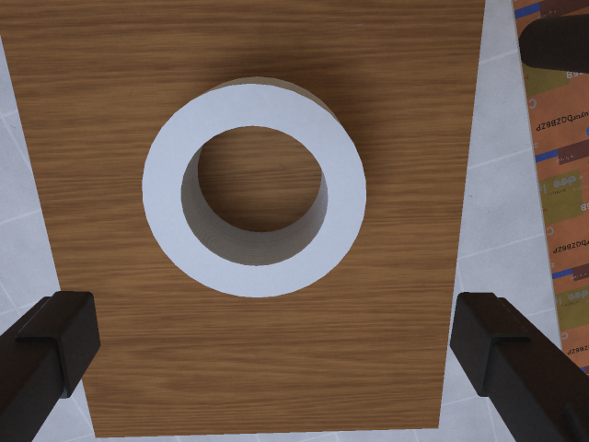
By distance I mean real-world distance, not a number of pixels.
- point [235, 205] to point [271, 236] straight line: 30 millimeters
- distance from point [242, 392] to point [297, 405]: 43 millimeters
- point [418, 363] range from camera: 337 millimeters
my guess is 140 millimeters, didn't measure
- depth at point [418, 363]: 337 millimeters
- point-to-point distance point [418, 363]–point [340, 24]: 235 millimeters
